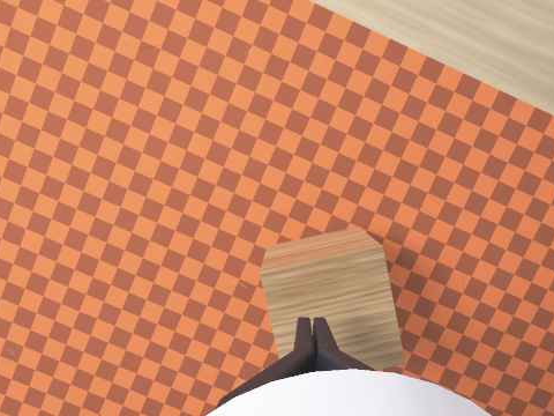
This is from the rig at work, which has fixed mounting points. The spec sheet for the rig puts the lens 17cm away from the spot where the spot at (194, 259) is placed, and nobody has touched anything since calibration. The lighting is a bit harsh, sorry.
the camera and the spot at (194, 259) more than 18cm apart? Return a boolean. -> False
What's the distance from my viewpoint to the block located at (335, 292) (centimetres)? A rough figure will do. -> 12cm.
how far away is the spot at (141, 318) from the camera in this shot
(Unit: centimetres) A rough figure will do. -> 17cm.
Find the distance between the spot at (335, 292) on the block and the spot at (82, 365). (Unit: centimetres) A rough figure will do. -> 14cm.
